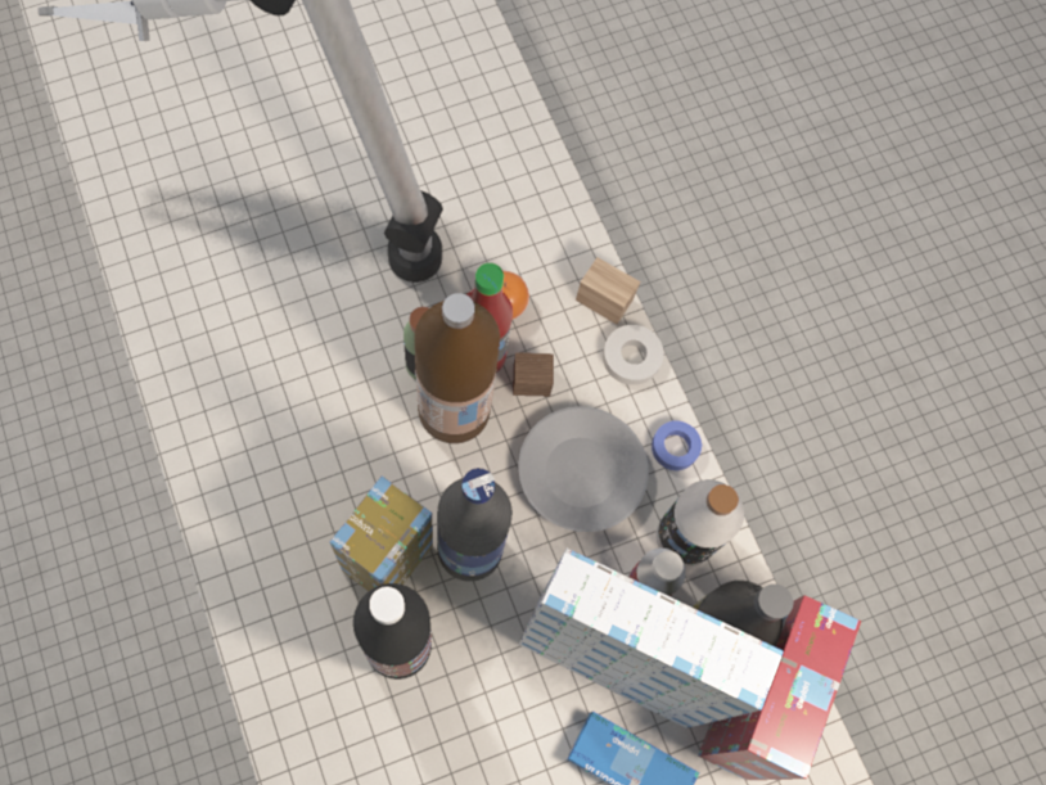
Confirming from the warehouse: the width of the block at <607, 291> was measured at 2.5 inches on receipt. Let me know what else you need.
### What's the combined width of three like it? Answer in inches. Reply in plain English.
It works out to 7.5 inches.

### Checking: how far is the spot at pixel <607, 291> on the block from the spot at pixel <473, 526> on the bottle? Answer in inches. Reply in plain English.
Straight-line distance, the spot at pixel <607, 291> on the block to the spot at pixel <473, 526> on the bottle: 15.5 inches.

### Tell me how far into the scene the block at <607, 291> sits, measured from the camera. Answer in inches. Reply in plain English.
The block at <607, 291> is at a depth of 53.1 inches.

